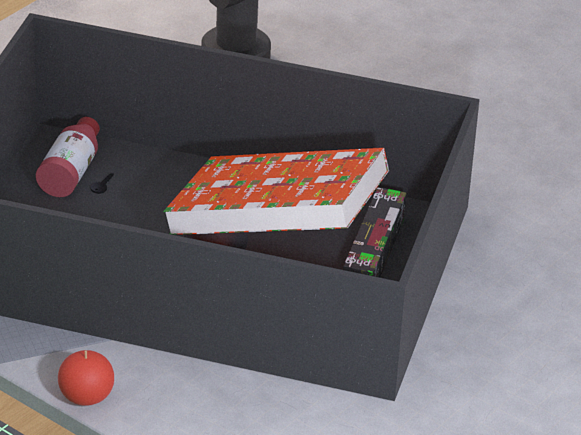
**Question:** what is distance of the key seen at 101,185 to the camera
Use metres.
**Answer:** 3.1 m

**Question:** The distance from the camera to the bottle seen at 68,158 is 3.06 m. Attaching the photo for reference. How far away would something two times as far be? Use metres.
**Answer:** 6.12 m

